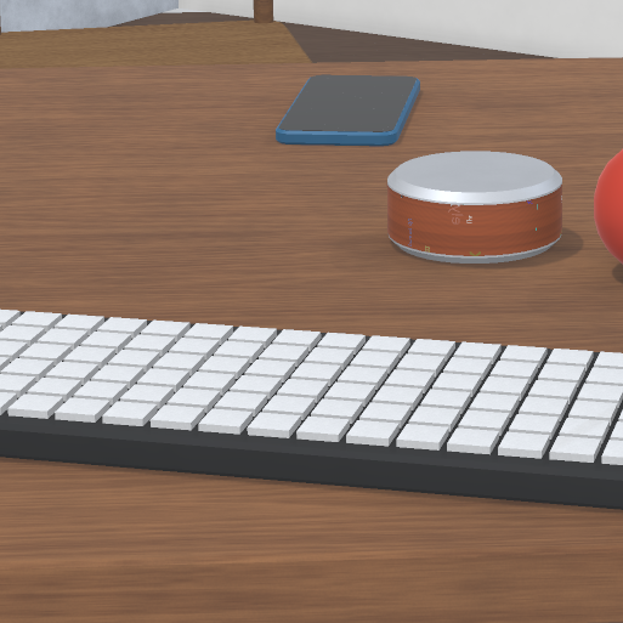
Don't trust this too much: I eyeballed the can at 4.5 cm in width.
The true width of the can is 8.3 cm.
